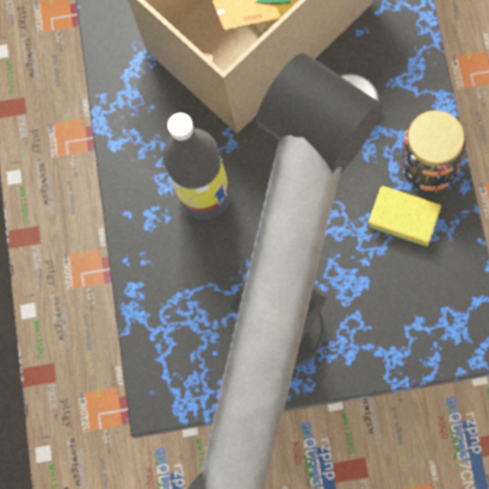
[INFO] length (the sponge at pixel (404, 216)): 0.3 ft
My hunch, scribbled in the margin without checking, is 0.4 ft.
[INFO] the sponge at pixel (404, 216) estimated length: 0.3 ft
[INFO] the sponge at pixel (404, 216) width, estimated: 0.2 ft
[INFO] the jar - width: 0.3 ft
